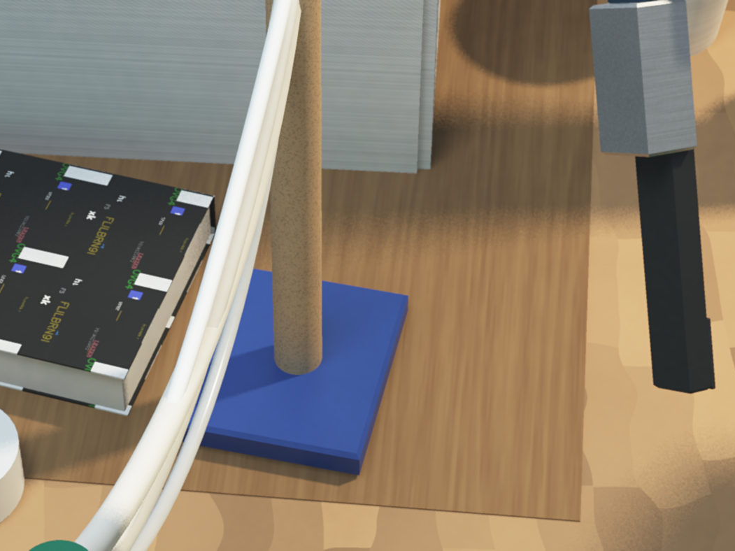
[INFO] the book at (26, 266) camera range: 113 cm
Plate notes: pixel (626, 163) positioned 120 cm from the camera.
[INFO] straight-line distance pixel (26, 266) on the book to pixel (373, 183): 18.8 cm
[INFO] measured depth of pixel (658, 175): 69.9 cm
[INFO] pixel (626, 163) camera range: 120 cm
